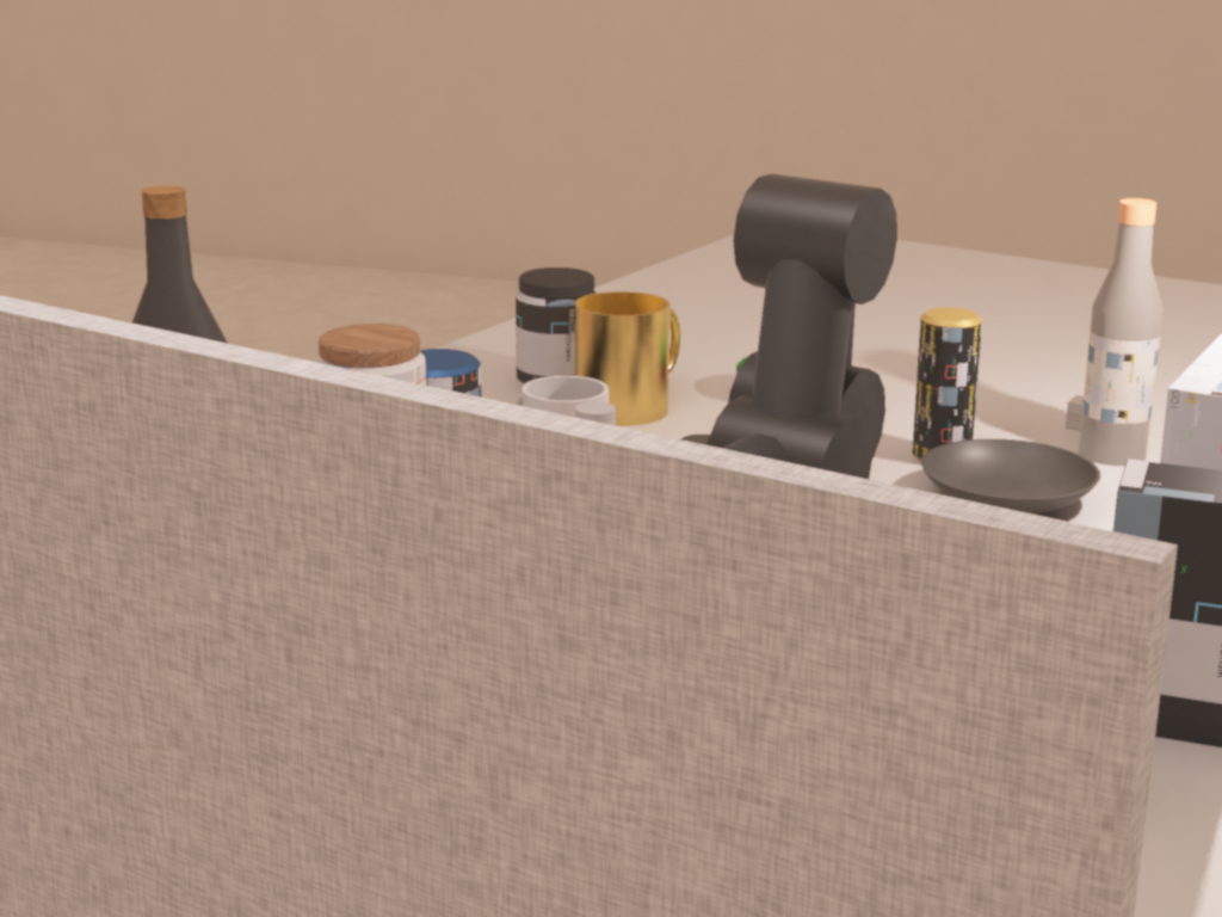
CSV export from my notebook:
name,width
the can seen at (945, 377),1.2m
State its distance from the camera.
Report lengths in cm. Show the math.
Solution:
1.2m can't be right, so I'll go by the picture.
Actual size ~ 5.1 cm
Edge pixels: (917, 383), (976, 387)
Size in pixels = sqrt((976 - 917)**2 + (387 - 383)**2) = 59 px
Focal length ~ 1870 px
Depth = focal length * actual size / size in pixels = 1870 * 5.1 / 59 = 161.6 cm
